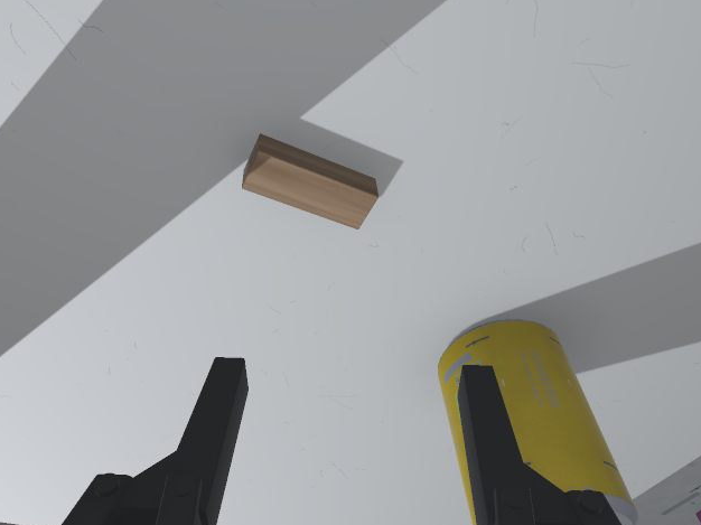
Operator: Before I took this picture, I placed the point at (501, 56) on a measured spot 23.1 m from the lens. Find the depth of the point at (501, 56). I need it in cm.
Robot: 23.1 m can't be right. It looks like about 23.1 cm.
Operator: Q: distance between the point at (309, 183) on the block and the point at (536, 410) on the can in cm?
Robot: about 15.3 cm
